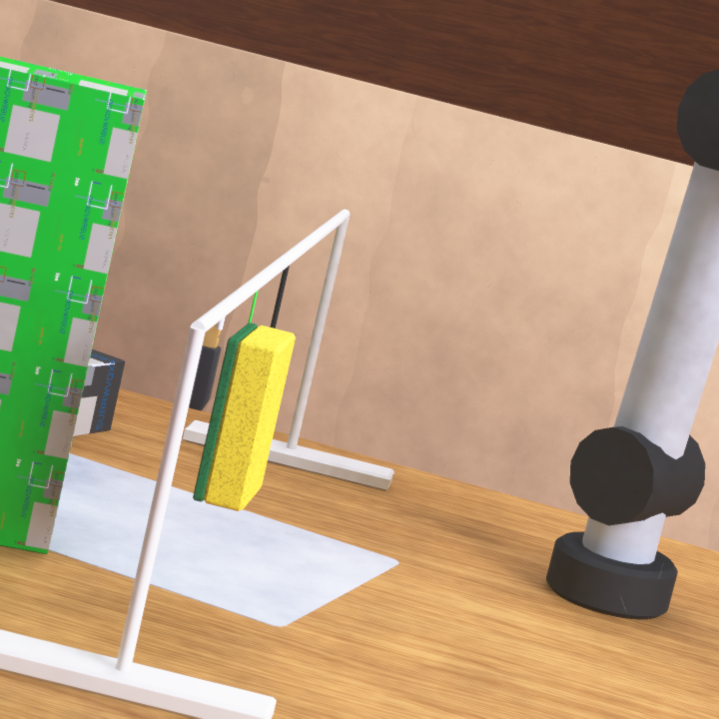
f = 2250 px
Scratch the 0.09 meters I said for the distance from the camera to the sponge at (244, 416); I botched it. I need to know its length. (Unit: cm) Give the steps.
Depth ≈ 128.4 cm
Opposite edges: (223, 506), (264, 326)
Apparent size = sqrt((264 - 223)^2 + (506 - 326)^2) = 185 px
Physical size = depth * apparent size / focal length = 128.4 * 185 / 2250 = 10.6 cm
